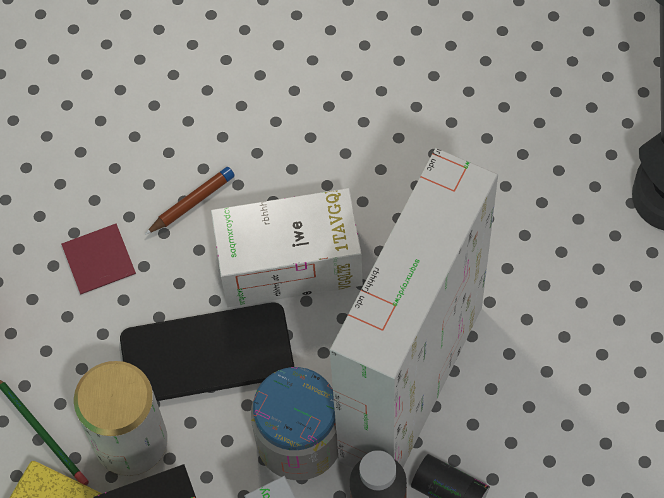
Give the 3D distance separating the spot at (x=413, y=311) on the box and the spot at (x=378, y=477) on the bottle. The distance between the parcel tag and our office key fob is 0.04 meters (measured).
~0.18 meters
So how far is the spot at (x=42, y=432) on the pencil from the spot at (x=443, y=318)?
~0.4 meters
